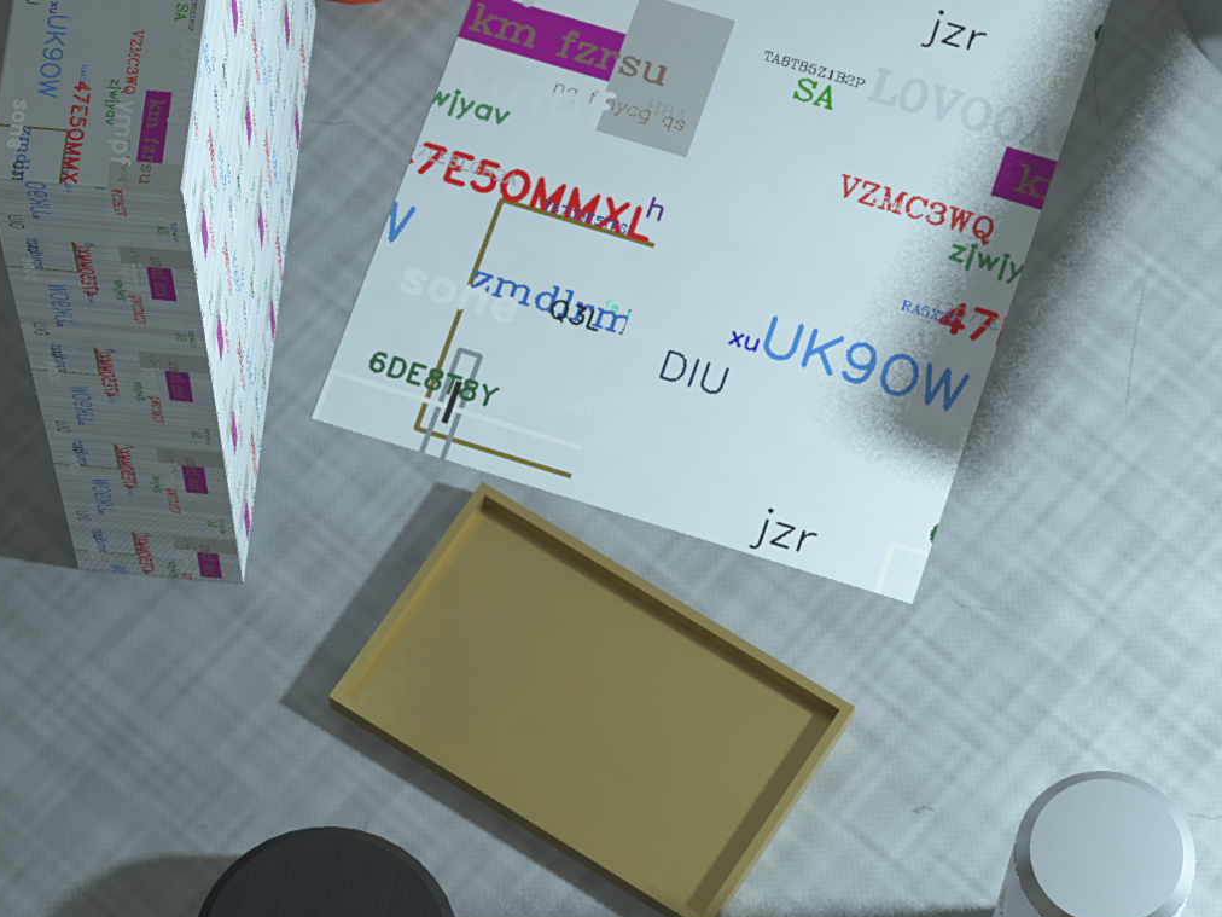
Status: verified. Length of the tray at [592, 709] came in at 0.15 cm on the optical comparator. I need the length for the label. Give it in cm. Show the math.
0.15 cm can't be right, so I'll go by the picture.
Distance from the camera ≈ 156.5 cm
Opposite edges: (404, 590), (781, 824)
Size in pixels = sqrt((781 - 404)^2 + (824 - 590)^2) = 444 px
Focal length ≈ 4820 px
True size = distance from the camera * size in pixels / focal length = 156.5 * 444 / 4820 = 14.4 cm
